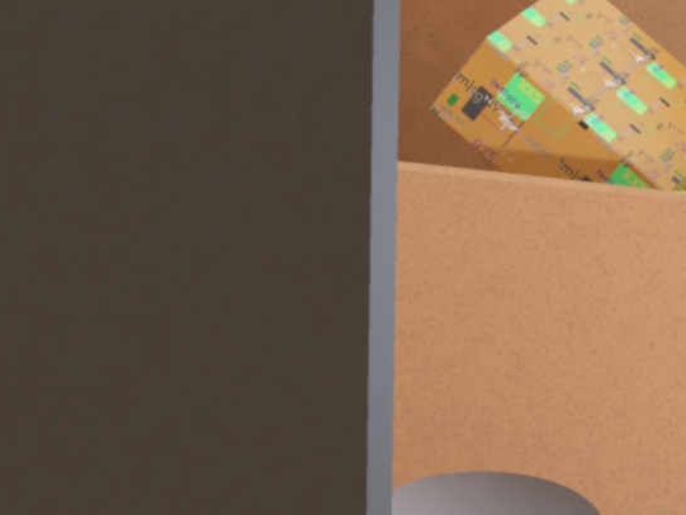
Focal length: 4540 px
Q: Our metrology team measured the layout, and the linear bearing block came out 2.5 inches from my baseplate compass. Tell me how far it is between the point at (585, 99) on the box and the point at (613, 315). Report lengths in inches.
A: approx. 4.8 inches
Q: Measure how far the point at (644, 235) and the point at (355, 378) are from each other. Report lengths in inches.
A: approx. 26.4 inches
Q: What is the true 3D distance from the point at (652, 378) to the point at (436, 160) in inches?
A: approx. 13.2 inches
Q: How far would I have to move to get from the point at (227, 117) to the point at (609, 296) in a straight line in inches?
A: approx. 26.6 inches
